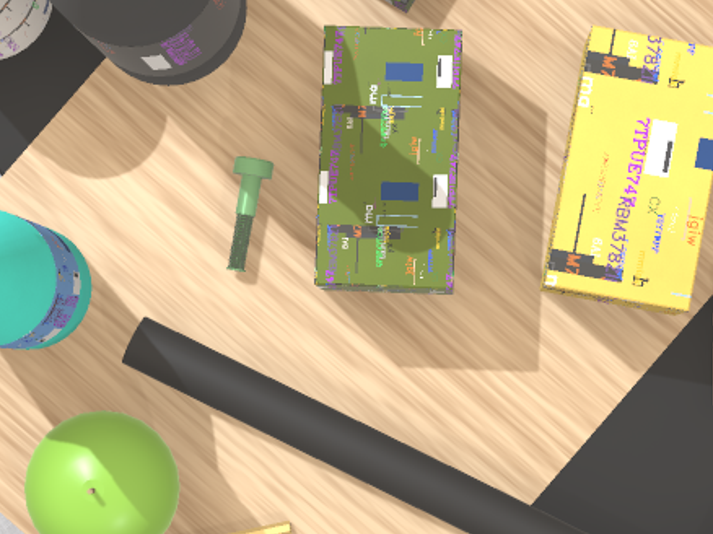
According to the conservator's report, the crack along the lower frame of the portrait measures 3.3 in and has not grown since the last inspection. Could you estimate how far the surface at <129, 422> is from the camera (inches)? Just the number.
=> 48.4
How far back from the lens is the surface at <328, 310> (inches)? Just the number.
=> 50.1
